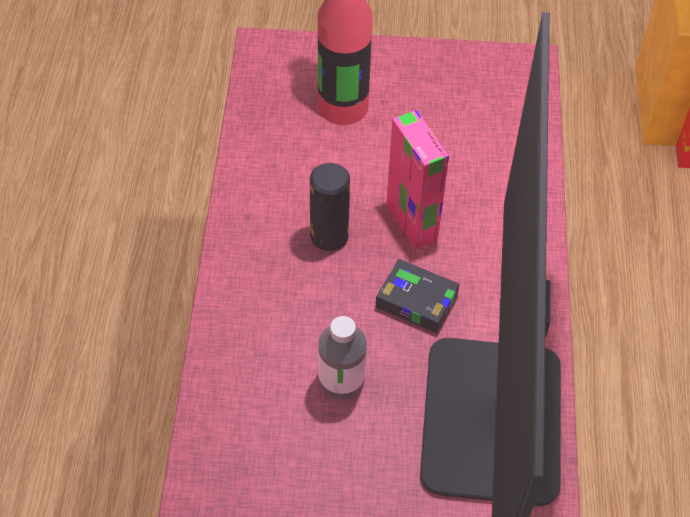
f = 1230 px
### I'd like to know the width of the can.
0.05 m.

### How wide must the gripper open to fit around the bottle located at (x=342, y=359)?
0.06 m.

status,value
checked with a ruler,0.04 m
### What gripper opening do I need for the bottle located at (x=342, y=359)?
0.04 m.

